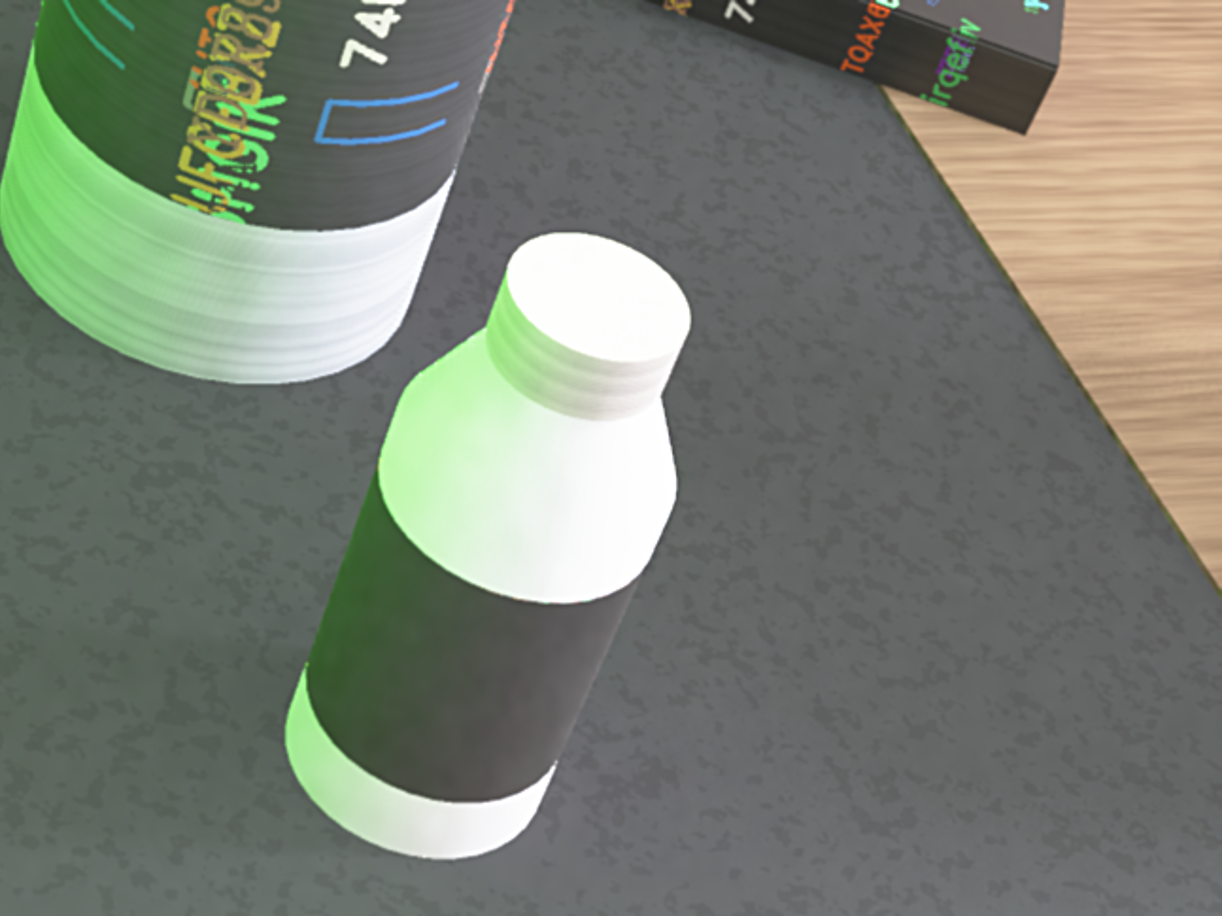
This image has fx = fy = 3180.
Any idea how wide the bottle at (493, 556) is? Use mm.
Approximately 47 millimeters
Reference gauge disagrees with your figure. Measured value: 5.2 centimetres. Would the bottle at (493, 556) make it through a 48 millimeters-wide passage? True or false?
False
